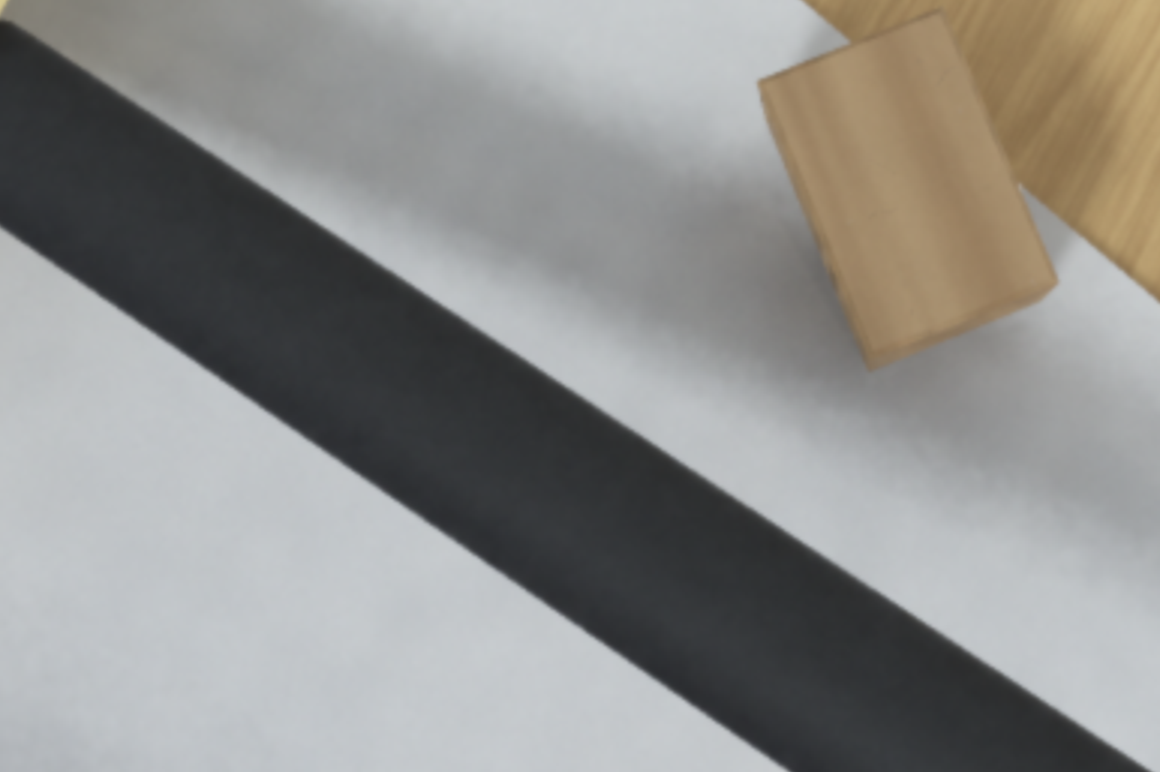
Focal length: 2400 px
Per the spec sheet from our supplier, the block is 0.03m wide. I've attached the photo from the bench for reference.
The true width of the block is 0.03m.
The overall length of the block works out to 0.044m.
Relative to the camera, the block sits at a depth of 0.342m.
